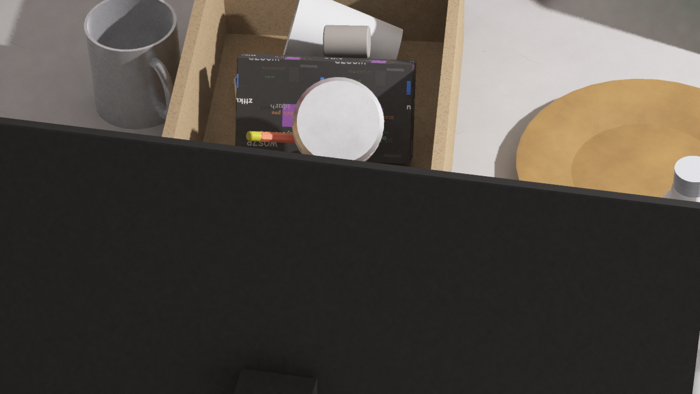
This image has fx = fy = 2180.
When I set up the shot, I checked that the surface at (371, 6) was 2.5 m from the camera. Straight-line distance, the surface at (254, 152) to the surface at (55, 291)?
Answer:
0.24 m.
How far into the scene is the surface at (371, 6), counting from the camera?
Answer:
2.5 m.
